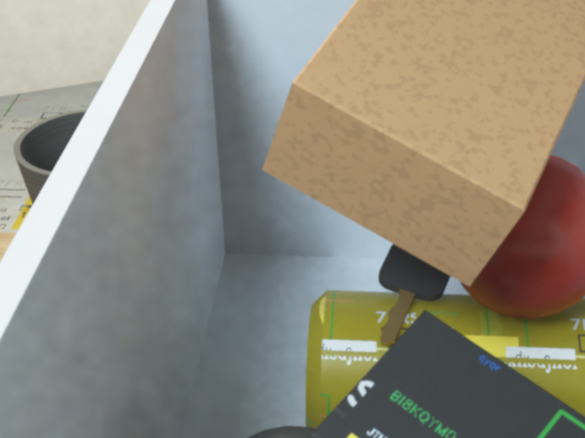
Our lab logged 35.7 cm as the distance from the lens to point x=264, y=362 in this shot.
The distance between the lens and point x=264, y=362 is 35.7 cm.
